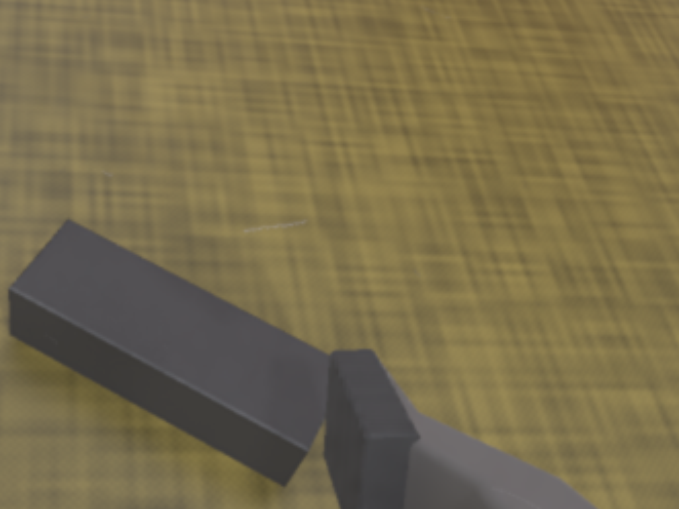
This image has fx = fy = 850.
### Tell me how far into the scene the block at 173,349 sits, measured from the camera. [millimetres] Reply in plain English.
187 millimeters, roughly.

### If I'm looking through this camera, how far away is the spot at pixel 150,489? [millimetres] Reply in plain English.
That's 186 millimeters.

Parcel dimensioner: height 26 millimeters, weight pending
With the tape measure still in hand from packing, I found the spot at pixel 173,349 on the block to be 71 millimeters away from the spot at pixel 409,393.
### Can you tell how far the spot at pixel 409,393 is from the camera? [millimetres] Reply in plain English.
Depth: 233 millimeters.

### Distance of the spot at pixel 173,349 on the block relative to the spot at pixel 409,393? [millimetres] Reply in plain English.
Straight line: 71 millimeters.

